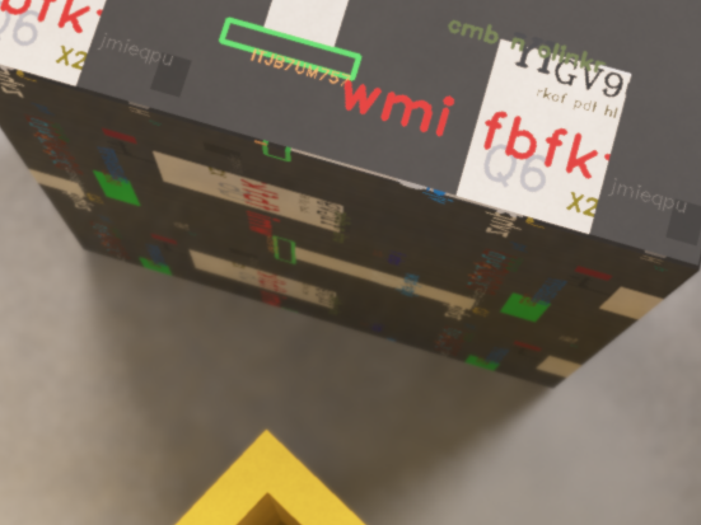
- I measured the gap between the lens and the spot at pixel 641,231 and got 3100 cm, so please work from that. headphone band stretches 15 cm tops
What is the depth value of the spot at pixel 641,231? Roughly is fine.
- 3100 cm can't be right. It looks like about 33 cm.
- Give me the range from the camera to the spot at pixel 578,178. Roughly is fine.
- 34 cm
